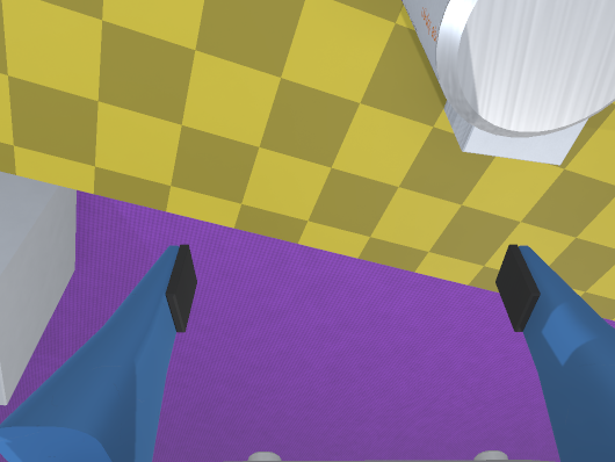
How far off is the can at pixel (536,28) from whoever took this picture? 0.104 meters
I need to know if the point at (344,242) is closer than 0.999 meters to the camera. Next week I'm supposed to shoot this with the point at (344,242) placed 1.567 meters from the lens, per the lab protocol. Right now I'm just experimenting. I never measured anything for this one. yep
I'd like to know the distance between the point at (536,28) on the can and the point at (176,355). 2.102 meters
